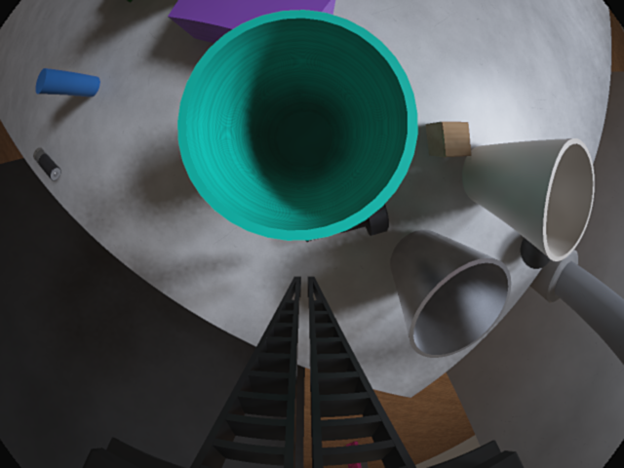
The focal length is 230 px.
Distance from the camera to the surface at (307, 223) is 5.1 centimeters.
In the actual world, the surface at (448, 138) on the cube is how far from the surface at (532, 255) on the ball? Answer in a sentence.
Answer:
It comes to 12.6 centimeters.
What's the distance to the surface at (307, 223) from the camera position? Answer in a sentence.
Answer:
That's 5.1 centimeters.
